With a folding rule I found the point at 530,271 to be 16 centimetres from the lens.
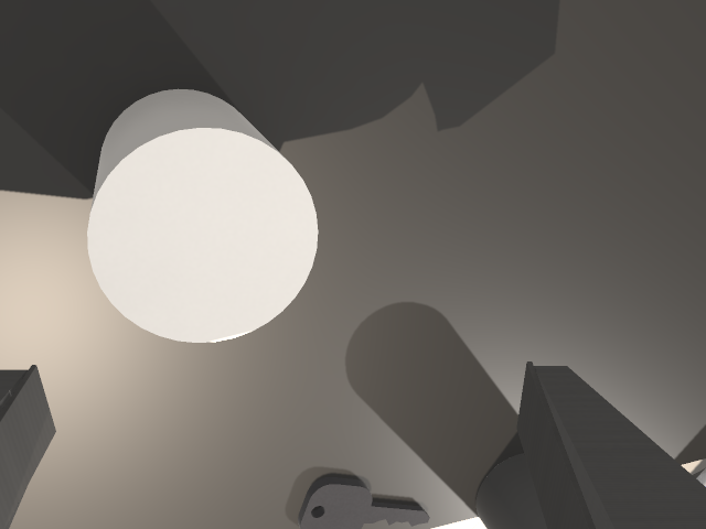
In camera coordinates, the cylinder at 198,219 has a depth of 8.9 centimetres.
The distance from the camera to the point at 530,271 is 16 centimetres.
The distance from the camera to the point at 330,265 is 14.4 centimetres.
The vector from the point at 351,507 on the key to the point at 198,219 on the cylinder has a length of 10.2 centimetres.
